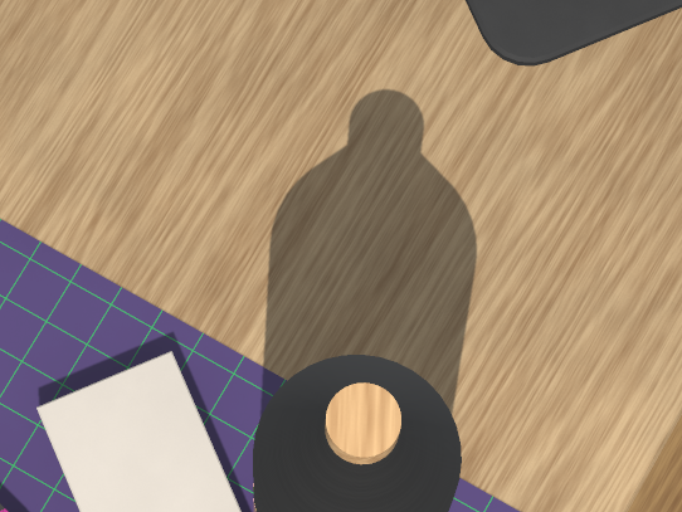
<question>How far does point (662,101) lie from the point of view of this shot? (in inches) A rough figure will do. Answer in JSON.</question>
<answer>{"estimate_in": 60}</answer>
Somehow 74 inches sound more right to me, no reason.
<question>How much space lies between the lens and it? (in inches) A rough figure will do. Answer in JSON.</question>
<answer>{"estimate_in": 60}</answer>
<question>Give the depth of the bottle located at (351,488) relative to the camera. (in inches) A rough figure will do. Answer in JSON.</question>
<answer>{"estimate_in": 46}</answer>
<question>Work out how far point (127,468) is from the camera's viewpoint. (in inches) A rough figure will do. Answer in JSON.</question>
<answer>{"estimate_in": 56}</answer>
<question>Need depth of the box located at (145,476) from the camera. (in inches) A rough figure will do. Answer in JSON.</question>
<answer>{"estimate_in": 56}</answer>
